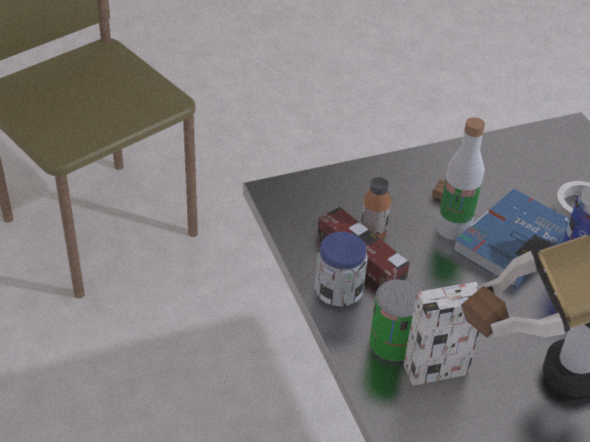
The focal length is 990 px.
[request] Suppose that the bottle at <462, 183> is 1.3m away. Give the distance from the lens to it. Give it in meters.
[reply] 1.3 metres
